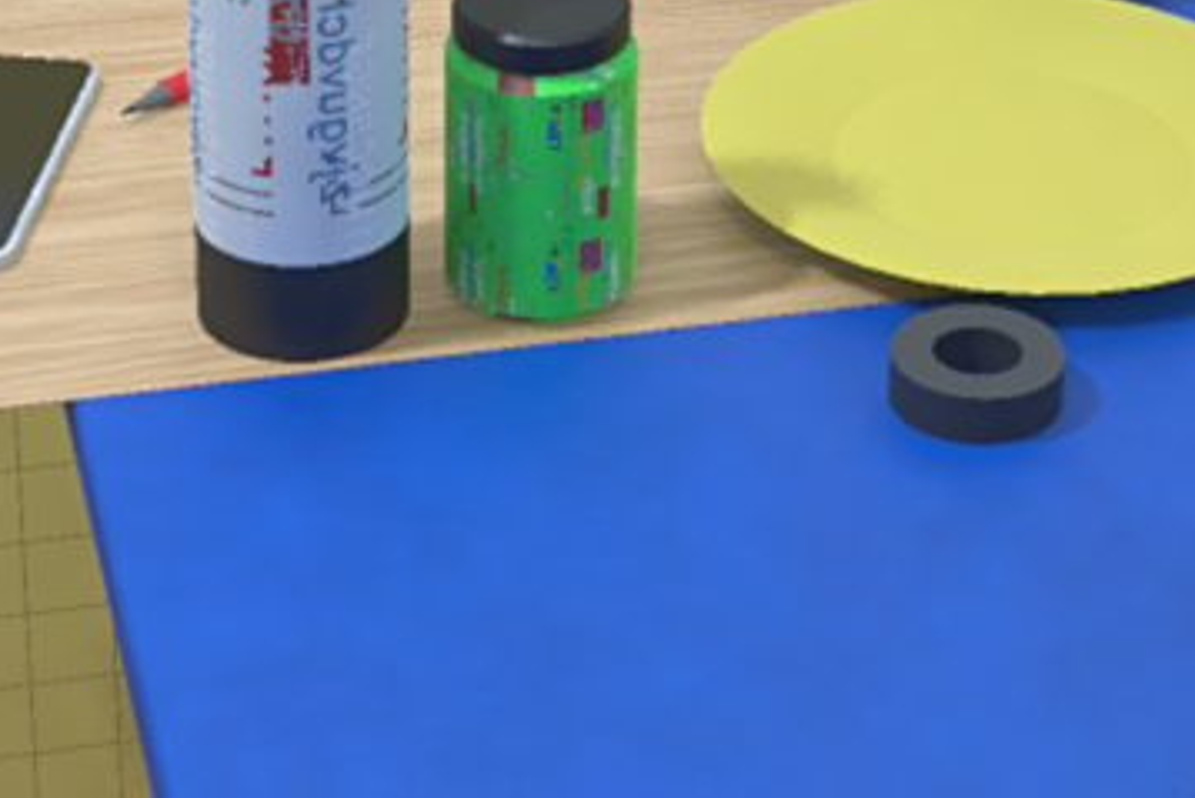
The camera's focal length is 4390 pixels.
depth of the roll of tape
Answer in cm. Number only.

151

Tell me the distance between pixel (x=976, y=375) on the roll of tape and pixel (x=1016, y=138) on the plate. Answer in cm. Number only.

20

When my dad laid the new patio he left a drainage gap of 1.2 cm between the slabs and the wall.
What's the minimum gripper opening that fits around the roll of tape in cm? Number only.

6

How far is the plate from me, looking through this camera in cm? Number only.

169

